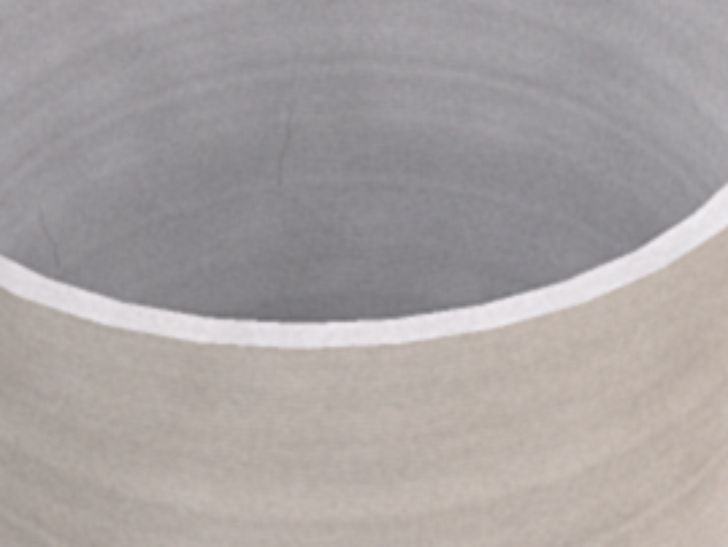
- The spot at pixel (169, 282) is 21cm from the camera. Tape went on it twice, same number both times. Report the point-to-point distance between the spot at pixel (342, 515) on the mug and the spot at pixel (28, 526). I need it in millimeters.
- Approximately 26 mm.
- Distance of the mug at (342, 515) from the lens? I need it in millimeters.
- Approximately 139 mm.
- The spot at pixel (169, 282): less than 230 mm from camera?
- Yes.
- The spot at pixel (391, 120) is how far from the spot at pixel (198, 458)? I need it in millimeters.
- Approximately 73 mm.
